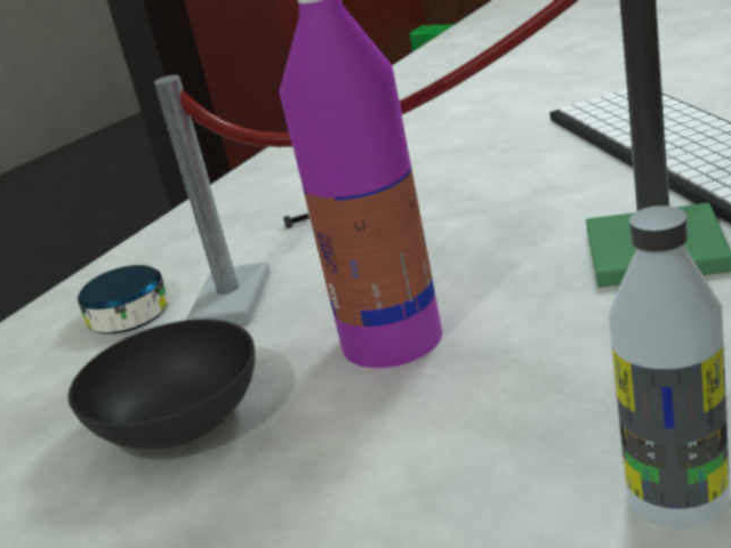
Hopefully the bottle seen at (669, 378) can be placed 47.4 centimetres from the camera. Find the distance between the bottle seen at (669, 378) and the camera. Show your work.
True size ≈ 6.0 cm
Endpoints: (614, 369), (724, 364)
Size in pixels = √((724 − 614)² + (369 − 364)²) = 110 px
Focal length ≈ 1020 px
Distance = focal length × true size ÷ size in pixels = 1020 × 6.0 ÷ 110 = 55.6 cm
